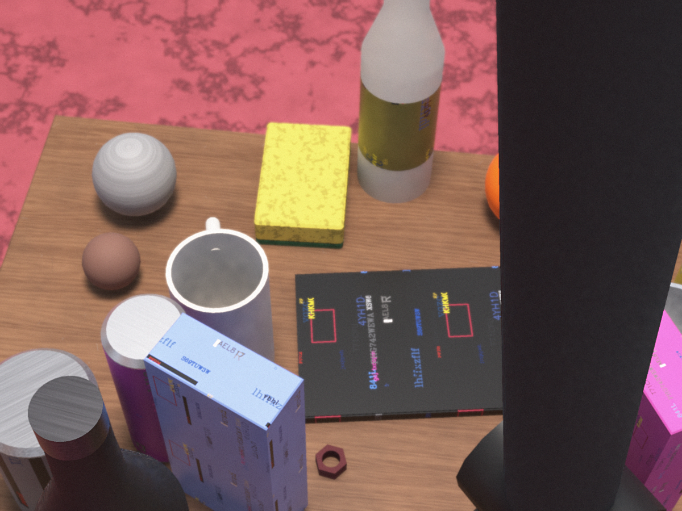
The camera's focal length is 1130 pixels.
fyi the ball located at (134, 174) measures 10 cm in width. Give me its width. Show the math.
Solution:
Physical size = 10.0 cm (as stated)
No estimate is needed, so the answer is 10.0 cm.
